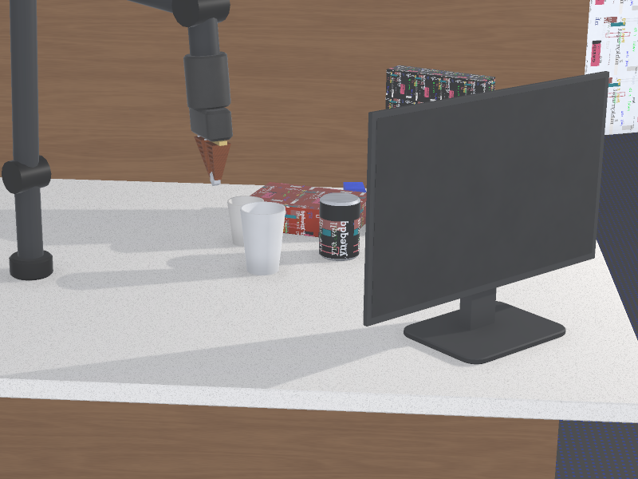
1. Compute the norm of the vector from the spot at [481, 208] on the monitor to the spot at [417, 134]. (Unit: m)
0.19 metres
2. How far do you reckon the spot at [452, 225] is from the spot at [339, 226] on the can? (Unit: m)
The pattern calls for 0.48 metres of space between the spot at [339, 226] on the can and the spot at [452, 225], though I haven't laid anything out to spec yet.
0.45 metres
